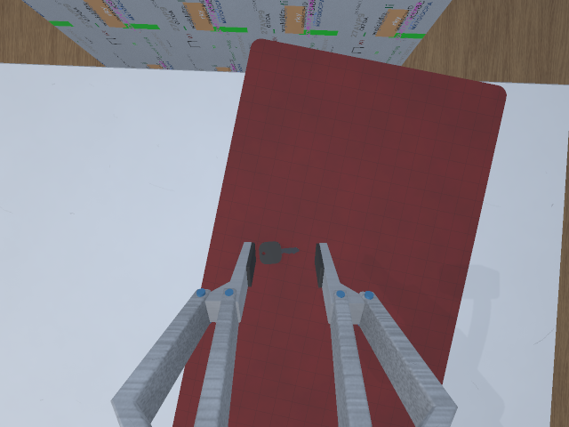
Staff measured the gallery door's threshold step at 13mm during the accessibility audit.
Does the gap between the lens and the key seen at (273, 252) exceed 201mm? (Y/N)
Y

